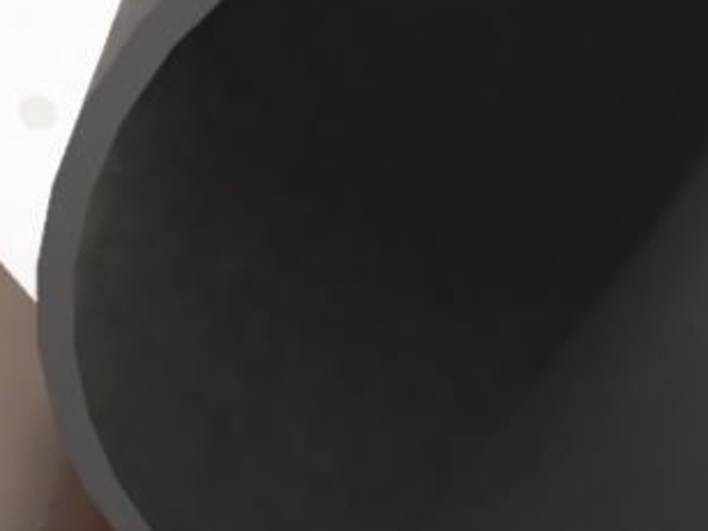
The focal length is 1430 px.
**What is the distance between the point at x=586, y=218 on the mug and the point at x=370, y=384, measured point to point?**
Roughly 0.052 metres.

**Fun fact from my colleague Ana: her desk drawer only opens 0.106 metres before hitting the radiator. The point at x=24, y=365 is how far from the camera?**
Looks like 0.74 metres.

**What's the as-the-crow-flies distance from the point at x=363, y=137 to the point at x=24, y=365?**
Somewhere around 0.55 metres.

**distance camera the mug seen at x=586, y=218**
Somewhere near 0.213 metres.

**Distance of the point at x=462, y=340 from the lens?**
About 0.191 metres from the camera.

